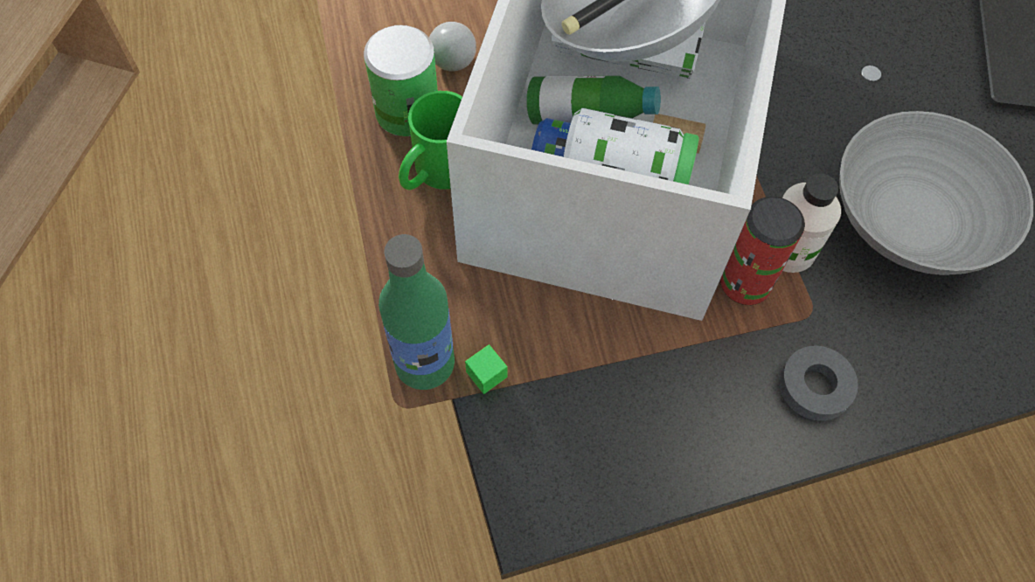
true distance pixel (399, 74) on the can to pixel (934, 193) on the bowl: 0.59 meters
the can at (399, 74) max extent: 0.12 meters
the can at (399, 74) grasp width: 0.07 meters
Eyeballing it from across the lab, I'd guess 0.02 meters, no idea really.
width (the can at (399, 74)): 0.07 meters
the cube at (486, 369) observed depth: 0.92 meters
